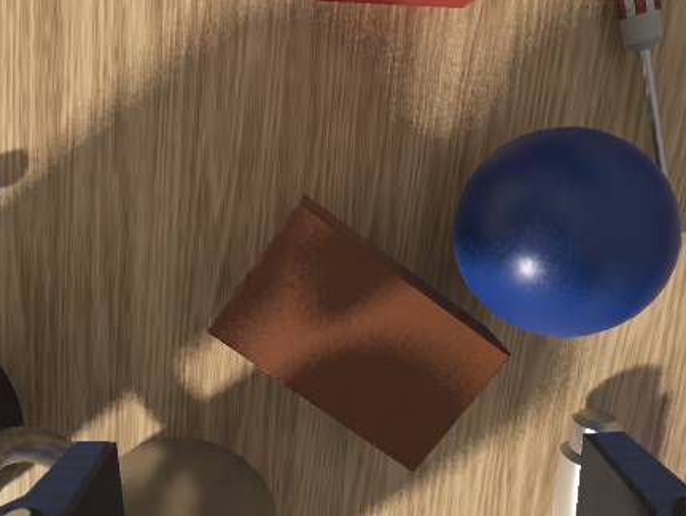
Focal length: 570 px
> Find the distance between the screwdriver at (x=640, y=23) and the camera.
Approx. 16.6 cm.
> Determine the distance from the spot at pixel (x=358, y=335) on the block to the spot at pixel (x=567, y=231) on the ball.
Approx. 6.3 cm.
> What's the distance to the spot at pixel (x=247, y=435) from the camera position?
Approx. 19.6 cm.
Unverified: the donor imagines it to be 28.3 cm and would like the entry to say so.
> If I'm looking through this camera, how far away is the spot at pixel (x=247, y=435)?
Approx. 19.6 cm.
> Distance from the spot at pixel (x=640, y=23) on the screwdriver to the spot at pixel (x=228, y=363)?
Approx. 16.3 cm.
